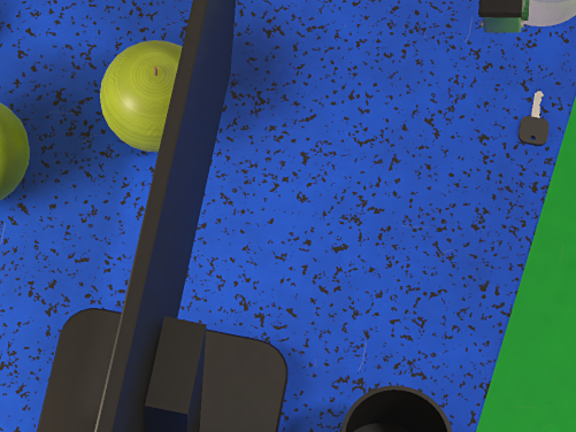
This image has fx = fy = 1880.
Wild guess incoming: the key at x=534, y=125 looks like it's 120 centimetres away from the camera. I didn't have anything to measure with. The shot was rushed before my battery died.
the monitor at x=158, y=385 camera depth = 108 centimetres.
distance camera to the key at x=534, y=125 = 145.8 centimetres.
